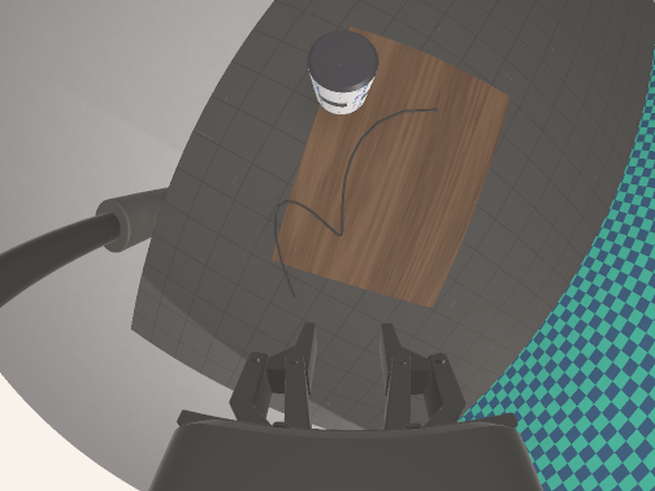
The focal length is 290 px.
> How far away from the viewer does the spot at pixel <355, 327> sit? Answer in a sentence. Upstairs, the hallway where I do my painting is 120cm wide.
Relative to the camera, the spot at pixel <355, 327> sits at a depth of 43cm.
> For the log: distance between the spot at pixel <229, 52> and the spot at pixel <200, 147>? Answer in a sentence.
In the real scene, the spot at pixel <229, 52> and the spot at pixel <200, 147> are separated by 100cm, point to point.
